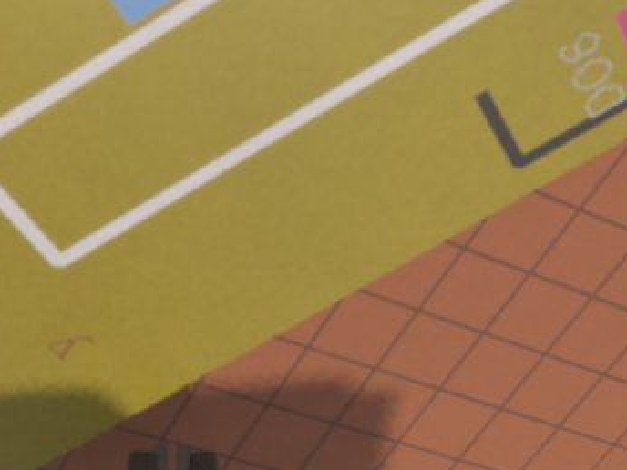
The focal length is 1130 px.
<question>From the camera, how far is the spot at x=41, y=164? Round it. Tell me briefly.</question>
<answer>10 cm.</answer>
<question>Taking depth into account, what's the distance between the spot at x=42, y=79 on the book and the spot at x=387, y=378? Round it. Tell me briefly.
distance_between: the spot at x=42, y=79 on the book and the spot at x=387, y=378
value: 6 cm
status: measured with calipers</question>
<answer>No need to estimate: it's 6 cm.</answer>
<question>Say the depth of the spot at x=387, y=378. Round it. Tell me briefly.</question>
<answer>The depth is 13 cm.</answer>
